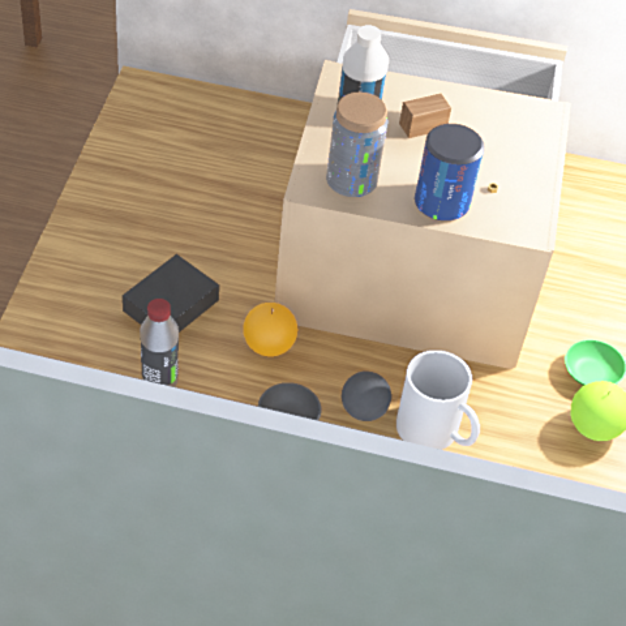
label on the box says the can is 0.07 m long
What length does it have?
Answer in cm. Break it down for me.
Physical span = 7.0 cm (given)
Answer: 7.0 cm
